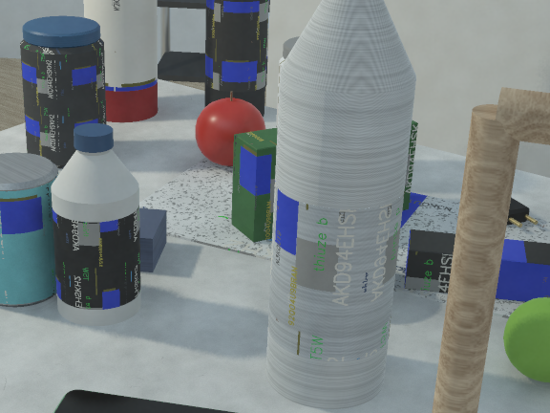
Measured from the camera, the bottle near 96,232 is 77 centimeters away.
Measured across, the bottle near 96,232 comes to 7 centimeters.
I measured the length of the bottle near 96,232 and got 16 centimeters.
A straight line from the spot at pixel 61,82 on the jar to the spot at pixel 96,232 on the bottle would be 33 centimeters long.
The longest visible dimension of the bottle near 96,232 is 16 centimeters.
